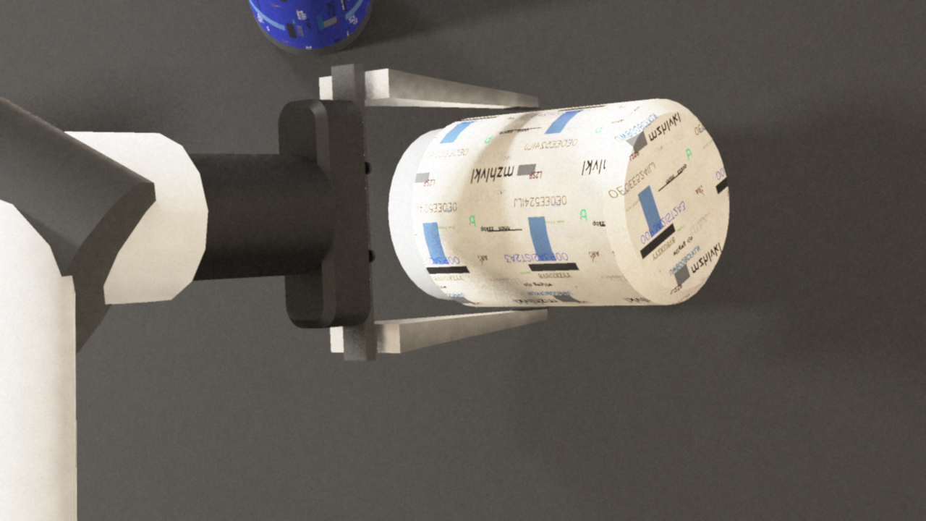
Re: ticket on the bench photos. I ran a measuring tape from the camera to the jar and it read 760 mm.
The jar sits 760 mm from the camera.
